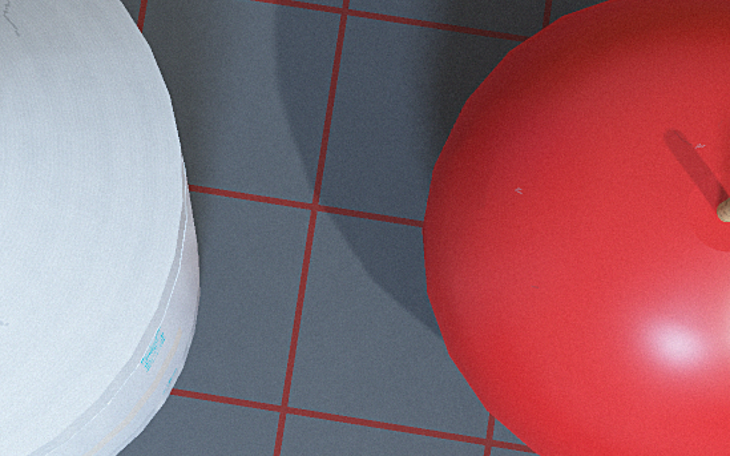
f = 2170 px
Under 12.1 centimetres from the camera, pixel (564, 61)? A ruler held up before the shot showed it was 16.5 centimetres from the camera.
No
